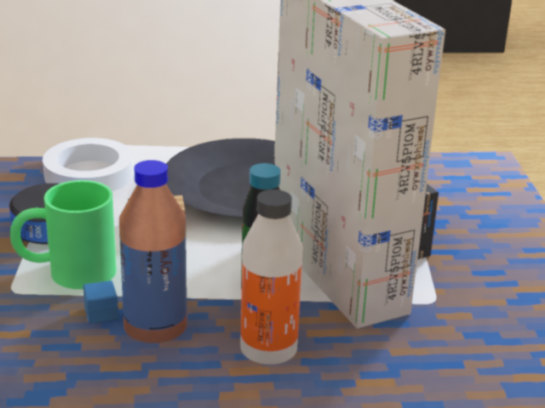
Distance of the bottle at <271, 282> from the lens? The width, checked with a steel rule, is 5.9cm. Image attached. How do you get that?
Real size: about 5.9 cm (from the question)
Endpoints: (242, 275), (301, 278)
Apparent size = sqrt((301 - 242)^2 + (278 - 275)^2) = 59 px
Focal length: about 1000 px
Depth = focal length * real size / apparent size = 1000 * 5.9 / 59 = 100.0 cm
